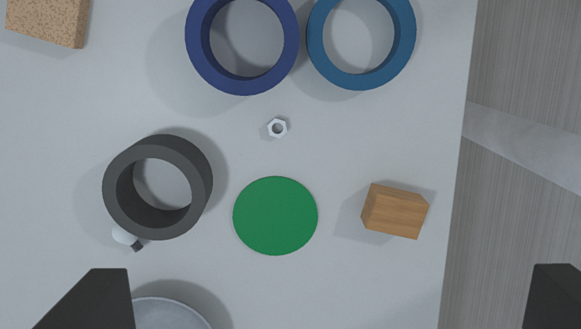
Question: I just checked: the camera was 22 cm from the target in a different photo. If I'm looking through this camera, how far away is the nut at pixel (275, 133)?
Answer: 42.9 cm.

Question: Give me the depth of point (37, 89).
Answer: 41.9 cm.

